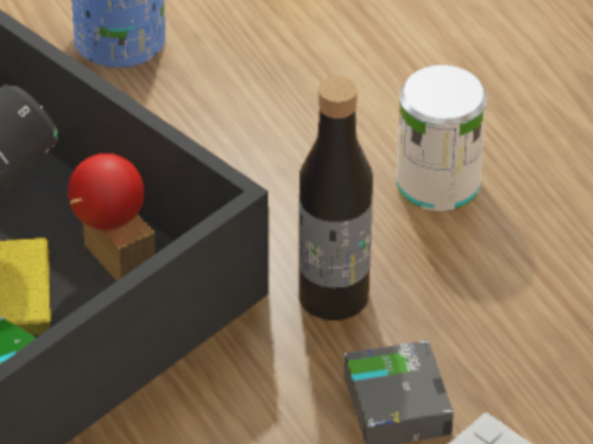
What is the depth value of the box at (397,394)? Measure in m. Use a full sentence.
The camera sees the box at (397,394) at a depth of 2.08 m.
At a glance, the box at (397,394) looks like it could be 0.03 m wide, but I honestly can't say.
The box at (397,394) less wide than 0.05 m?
no
